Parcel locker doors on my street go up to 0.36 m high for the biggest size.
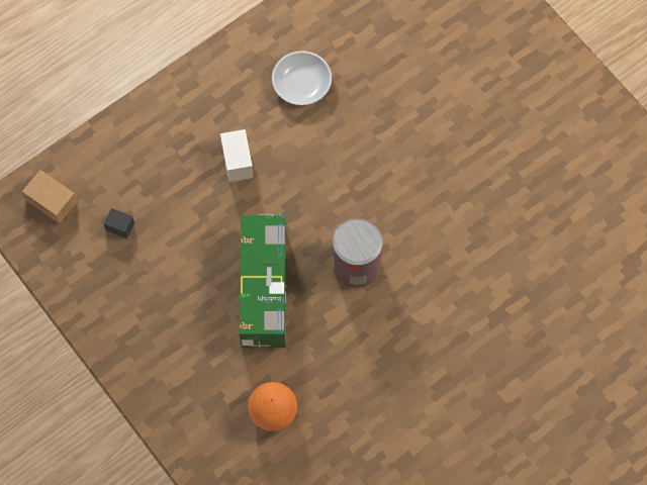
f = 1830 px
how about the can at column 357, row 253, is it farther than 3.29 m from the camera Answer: No
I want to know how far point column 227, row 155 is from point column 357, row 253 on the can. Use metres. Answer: 0.28 m
